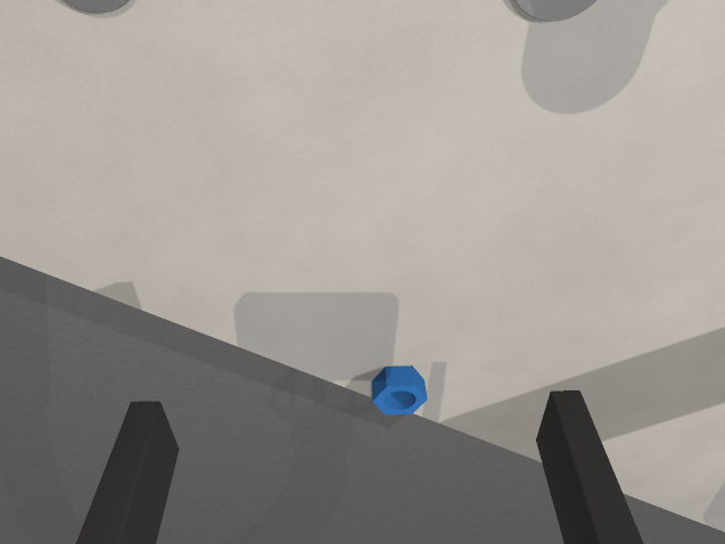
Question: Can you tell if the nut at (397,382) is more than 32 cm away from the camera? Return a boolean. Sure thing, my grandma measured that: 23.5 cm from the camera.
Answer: false

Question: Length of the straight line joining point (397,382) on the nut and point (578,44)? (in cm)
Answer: 13.7 cm

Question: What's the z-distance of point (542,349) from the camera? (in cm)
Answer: 23.9 cm

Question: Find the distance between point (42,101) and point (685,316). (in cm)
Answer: 23 cm

